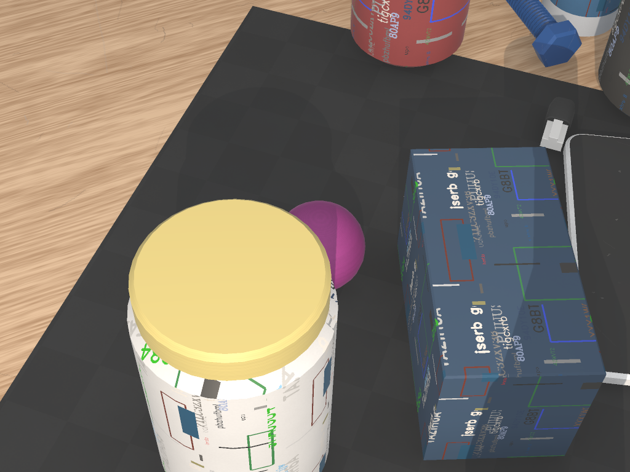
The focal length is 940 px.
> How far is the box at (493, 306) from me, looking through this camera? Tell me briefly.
368 millimeters.
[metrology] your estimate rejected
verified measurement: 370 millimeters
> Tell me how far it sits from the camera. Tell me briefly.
According to the information above, 370 millimeters.
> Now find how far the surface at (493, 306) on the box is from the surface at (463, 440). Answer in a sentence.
It comes to 62 millimeters.
